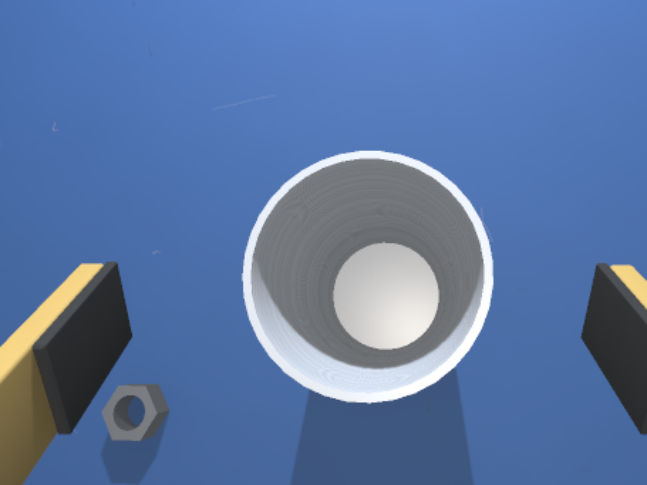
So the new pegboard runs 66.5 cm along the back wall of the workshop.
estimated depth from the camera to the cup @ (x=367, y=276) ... 27.6 cm
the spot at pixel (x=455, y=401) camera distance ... 26 cm
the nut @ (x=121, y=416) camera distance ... 28.5 cm
